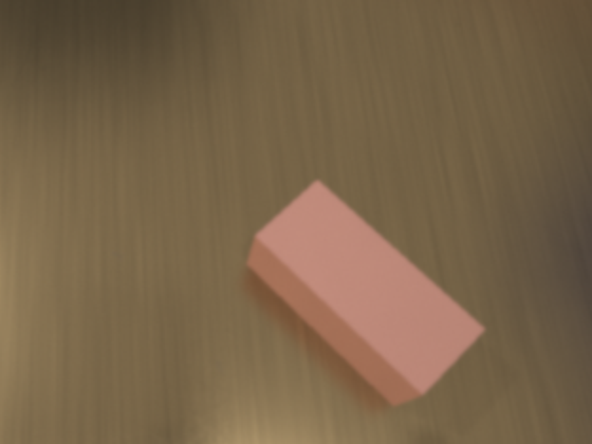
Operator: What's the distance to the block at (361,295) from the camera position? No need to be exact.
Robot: 6 inches
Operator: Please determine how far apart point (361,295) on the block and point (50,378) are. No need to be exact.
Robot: 3 inches
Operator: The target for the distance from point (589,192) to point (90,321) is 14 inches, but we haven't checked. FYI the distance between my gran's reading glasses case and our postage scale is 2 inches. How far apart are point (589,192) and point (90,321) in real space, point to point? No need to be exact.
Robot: 6 inches
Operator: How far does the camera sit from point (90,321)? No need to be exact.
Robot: 6 inches
